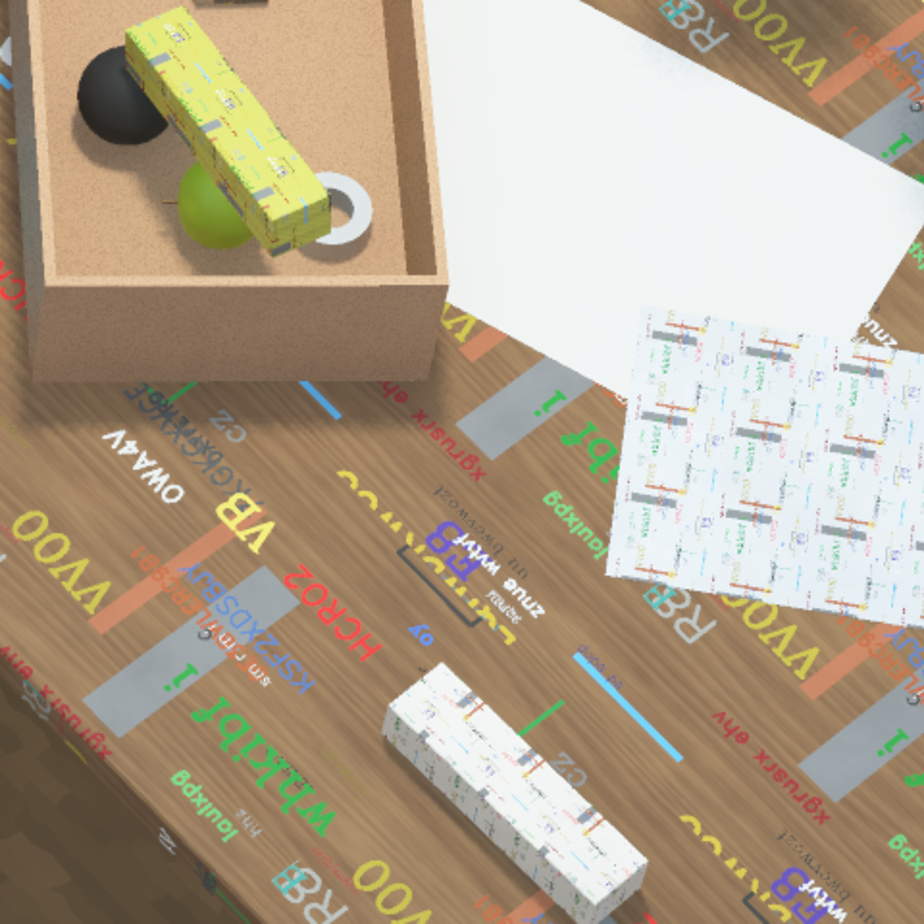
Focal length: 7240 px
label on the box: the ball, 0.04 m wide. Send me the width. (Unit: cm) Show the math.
True size = 4.0 cm (as stated)
No estimate is needed, so the answer is 4.0 cm.
